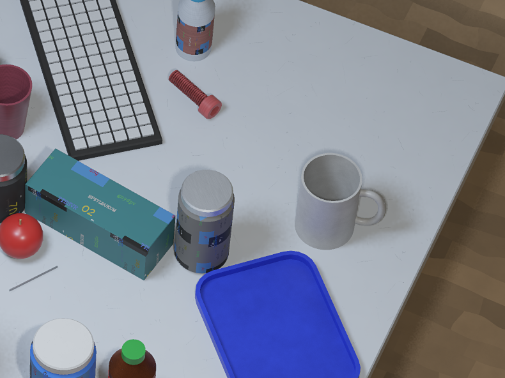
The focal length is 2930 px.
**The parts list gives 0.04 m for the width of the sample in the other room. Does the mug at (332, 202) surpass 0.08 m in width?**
yes

